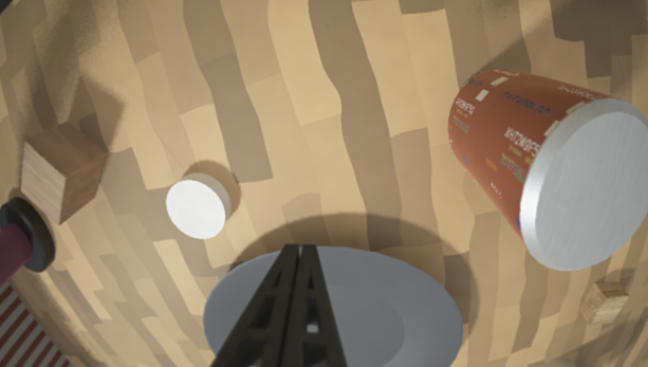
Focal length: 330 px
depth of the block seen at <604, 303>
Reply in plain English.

The block seen at <604, 303> is at a depth of 8.5 inches.

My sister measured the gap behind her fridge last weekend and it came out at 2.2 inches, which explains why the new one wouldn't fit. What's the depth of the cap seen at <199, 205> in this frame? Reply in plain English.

The cap seen at <199, 205> is at a depth of 8.6 inches.

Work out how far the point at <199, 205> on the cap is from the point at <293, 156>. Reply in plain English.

The segment joining the point at <199, 205> on the cap and the point at <293, 156> has a length of 2.9 inches.

